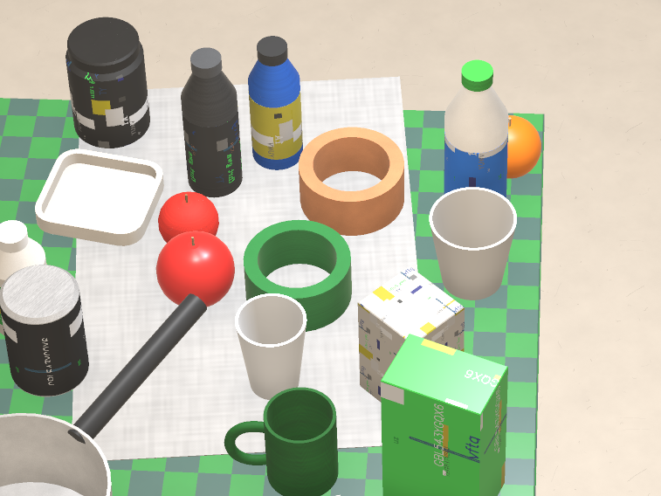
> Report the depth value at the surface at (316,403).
2.53 metres
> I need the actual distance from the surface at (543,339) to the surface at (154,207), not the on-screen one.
0.92 metres
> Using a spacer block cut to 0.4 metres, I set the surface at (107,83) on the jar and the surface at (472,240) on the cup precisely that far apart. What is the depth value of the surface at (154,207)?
2.82 metres
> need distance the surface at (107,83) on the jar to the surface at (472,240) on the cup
0.4 metres
